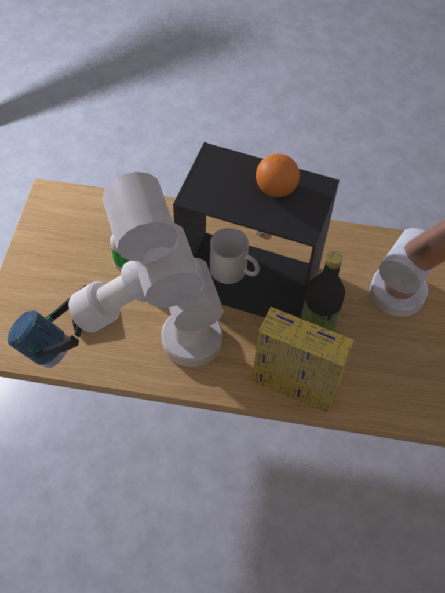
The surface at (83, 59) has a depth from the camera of 314 centimetres.
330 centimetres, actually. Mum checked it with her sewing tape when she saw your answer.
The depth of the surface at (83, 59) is 330 centimetres.
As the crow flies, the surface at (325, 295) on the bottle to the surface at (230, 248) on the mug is 36 centimetres.
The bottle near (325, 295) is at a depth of 157 centimetres.
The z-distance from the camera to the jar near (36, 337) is 151 centimetres.
